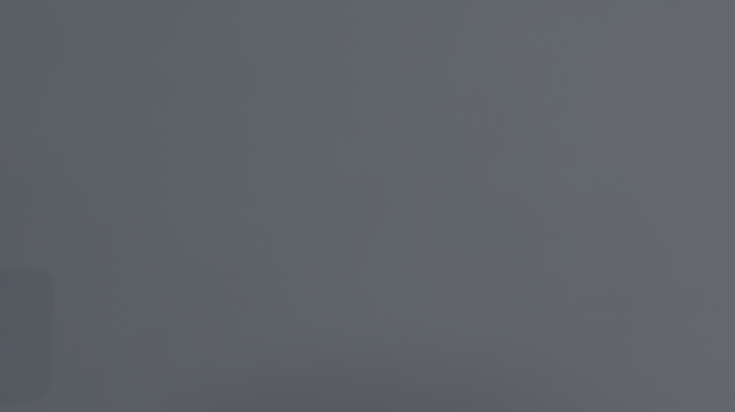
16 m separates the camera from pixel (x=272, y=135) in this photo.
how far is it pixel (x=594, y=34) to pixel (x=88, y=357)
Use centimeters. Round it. 14 cm
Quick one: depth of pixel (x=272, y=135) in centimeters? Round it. About 16 cm, going by the photo. Is 16 m a typo?
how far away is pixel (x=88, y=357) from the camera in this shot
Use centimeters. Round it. 17 cm
